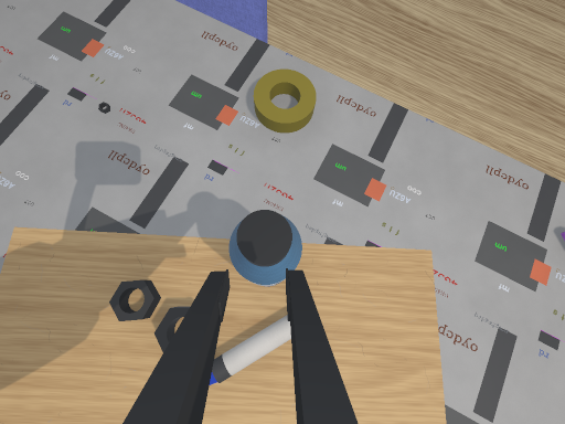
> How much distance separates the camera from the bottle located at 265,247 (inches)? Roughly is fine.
6 inches.
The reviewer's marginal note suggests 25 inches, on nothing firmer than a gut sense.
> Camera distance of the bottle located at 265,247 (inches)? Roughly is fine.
6 inches.
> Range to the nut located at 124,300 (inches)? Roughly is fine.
10 inches.
